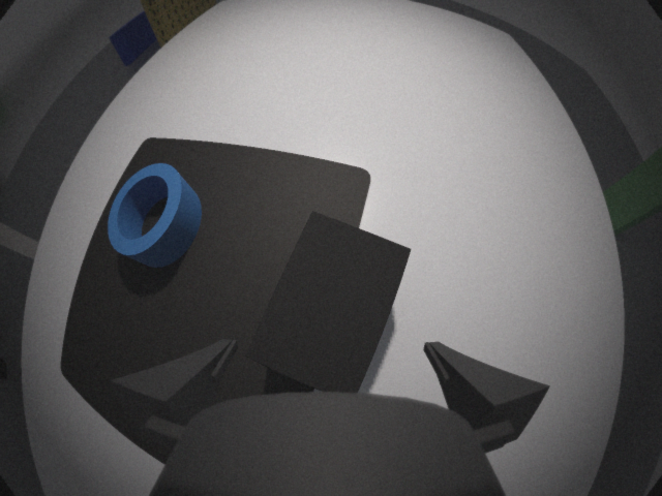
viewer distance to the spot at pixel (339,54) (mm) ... 368
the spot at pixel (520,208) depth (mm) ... 267
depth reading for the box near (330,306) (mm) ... 157
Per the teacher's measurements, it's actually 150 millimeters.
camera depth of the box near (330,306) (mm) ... 150
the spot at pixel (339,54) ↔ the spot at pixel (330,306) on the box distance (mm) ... 432
